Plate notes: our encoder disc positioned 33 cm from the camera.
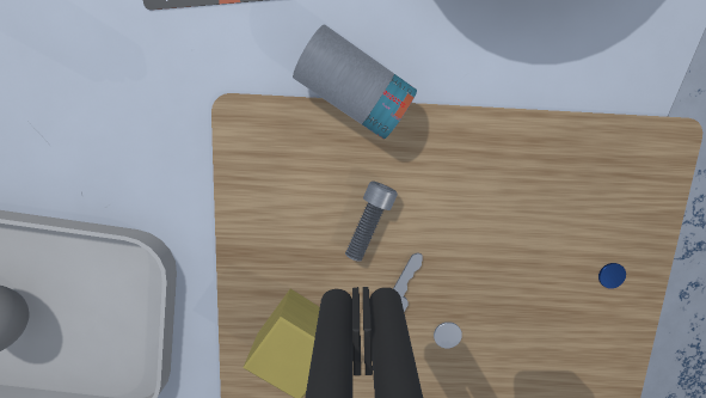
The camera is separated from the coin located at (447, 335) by 26.7 cm.
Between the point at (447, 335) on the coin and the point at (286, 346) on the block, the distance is 11.2 cm.
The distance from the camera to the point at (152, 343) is 26.8 cm.
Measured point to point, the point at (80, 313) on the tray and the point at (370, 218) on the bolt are 20.4 cm apart.
